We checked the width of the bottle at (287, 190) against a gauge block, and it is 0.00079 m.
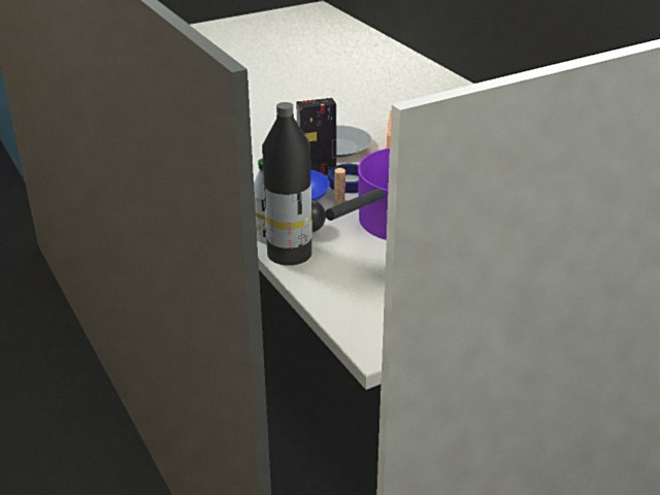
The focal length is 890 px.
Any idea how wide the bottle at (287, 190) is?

I think there's been a mix-up: it looks like 0.08 m, not 0.00079 m.

